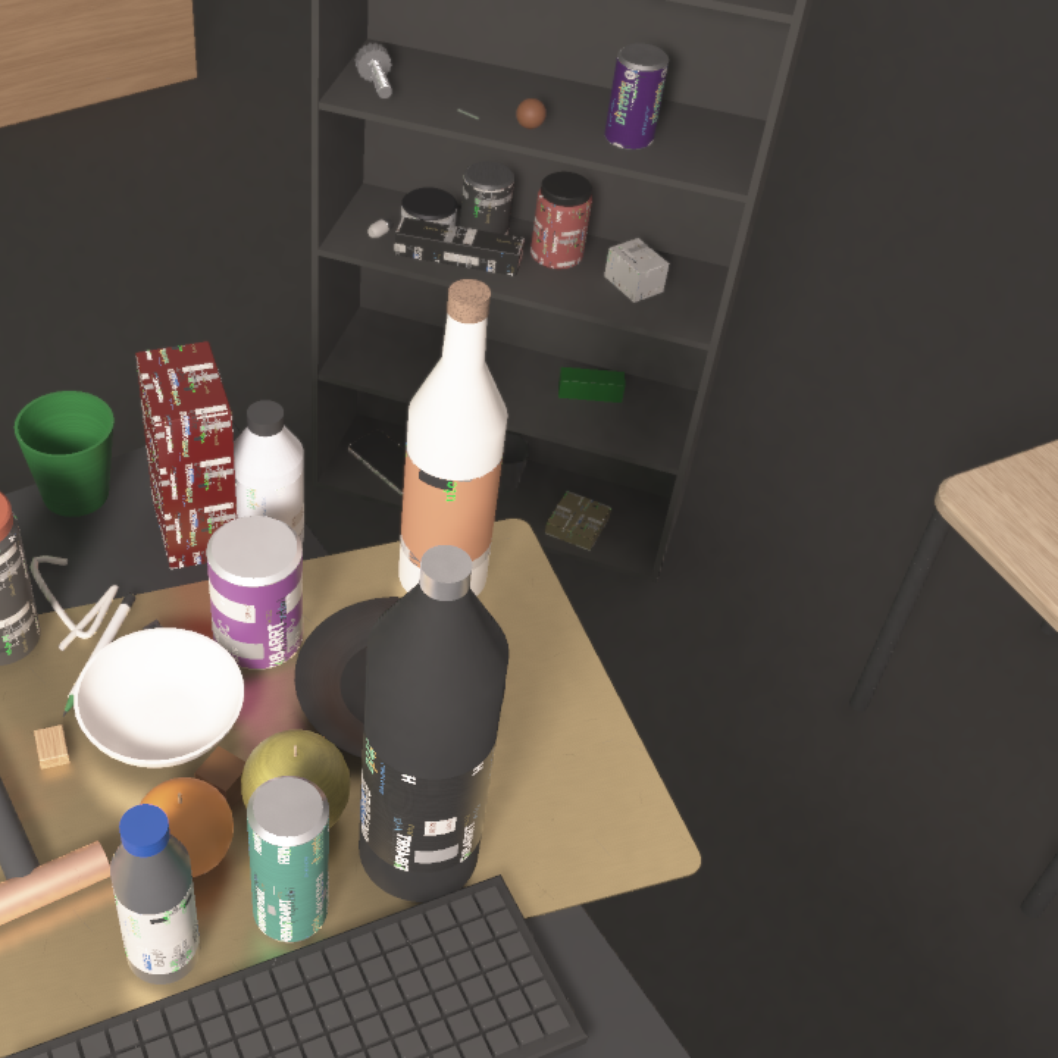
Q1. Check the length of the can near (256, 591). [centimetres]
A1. Roughly 12.5 cm at its longest.

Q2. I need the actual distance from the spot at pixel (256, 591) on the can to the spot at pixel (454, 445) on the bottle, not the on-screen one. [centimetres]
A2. That's roughly 18.6 cm.

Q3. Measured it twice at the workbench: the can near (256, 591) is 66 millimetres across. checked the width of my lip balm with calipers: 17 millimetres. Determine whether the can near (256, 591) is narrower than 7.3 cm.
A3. yes

